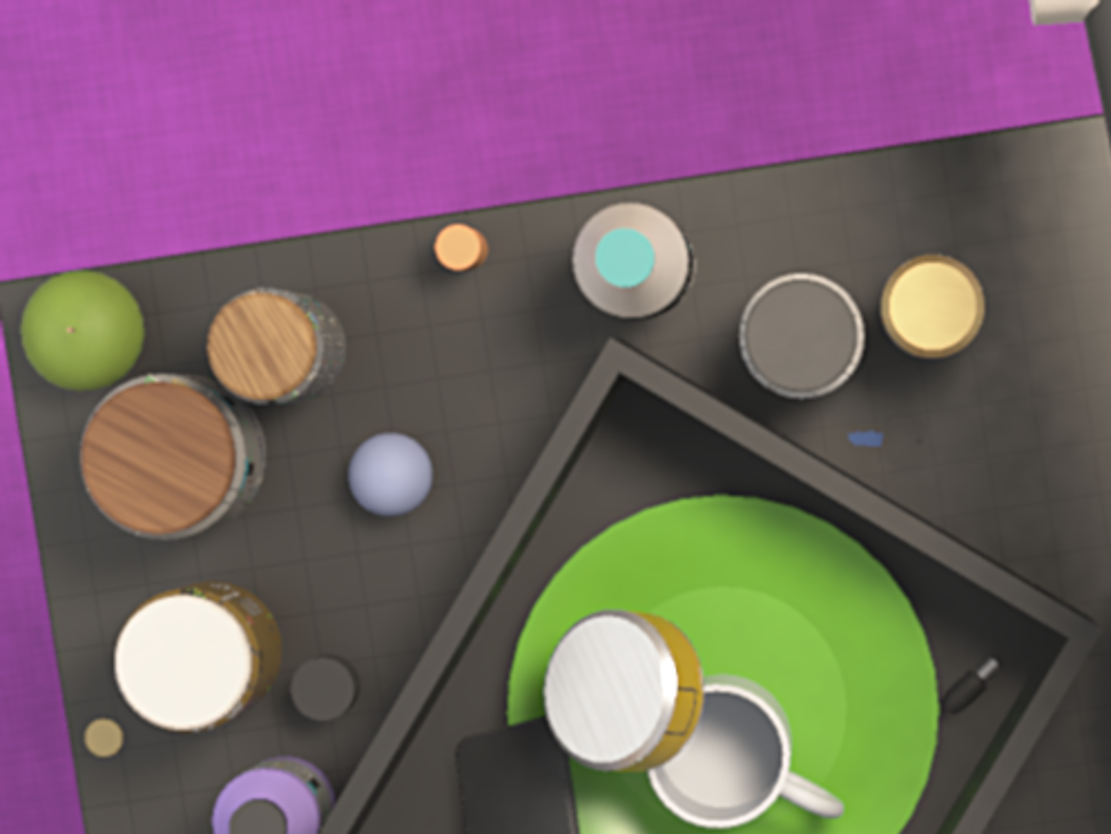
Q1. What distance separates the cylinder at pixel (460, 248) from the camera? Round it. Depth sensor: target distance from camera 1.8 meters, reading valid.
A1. 1.8 meters.

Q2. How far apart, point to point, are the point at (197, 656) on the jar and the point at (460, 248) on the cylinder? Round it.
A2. 0.2 meters.

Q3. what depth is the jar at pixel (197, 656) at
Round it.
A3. 1.8 meters.

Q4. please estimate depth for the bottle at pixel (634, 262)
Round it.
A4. 1.7 meters.

